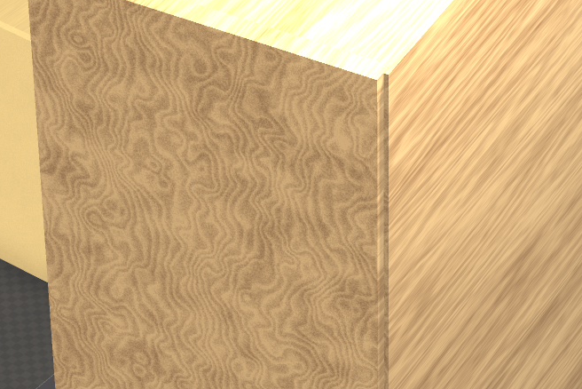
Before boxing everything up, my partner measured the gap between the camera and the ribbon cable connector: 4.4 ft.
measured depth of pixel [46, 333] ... 13.4 ft
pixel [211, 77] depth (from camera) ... 8.5 ft
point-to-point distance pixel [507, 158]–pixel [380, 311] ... 0.6 ft
